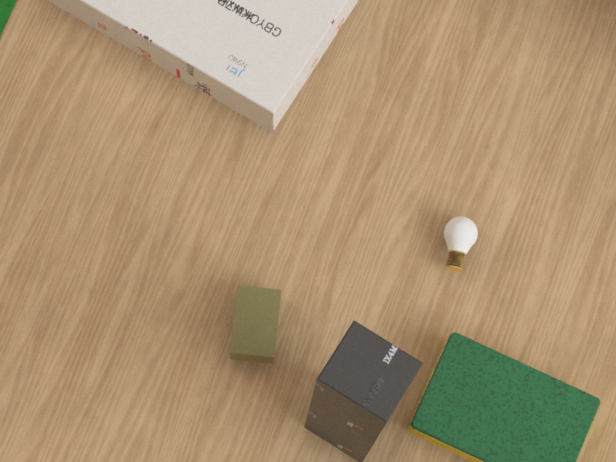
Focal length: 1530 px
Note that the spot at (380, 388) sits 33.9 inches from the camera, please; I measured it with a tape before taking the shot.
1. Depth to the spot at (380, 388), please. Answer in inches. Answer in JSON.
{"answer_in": 33.9}
